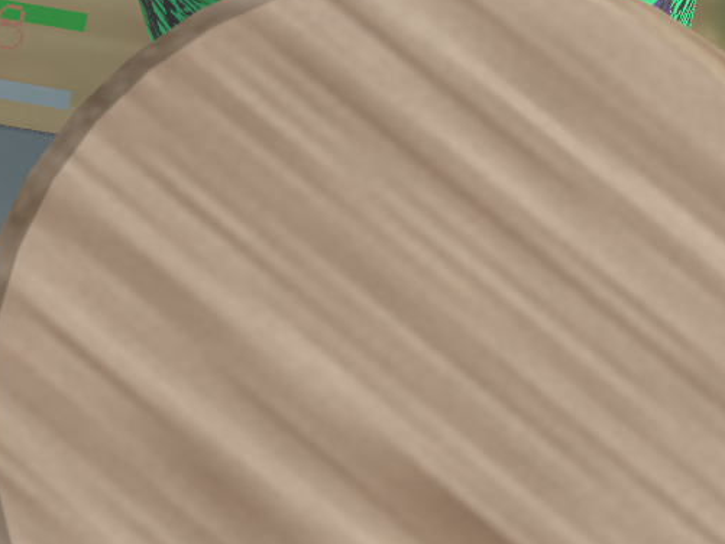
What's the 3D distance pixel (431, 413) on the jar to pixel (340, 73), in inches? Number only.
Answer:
0.9
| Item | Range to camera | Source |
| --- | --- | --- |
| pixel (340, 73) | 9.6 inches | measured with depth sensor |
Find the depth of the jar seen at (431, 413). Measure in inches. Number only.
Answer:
9.4
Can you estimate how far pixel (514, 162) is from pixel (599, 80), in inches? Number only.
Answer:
0.3
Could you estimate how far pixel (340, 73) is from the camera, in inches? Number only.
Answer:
9.6
